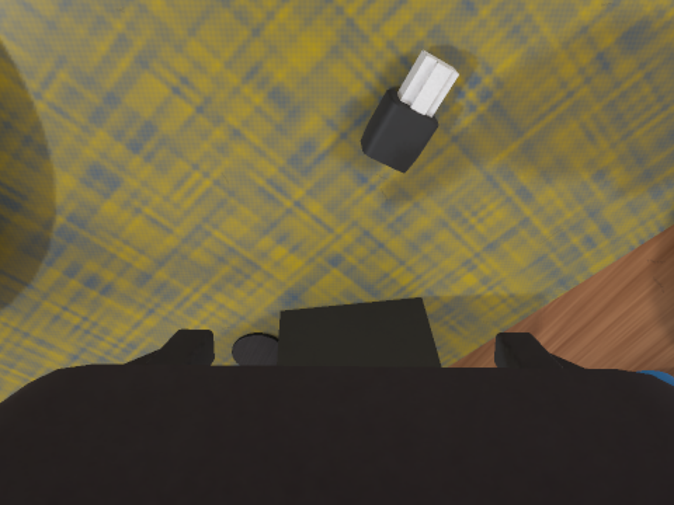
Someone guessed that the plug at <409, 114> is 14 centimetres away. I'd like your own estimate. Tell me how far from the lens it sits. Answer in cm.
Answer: 14.5 centimetres.
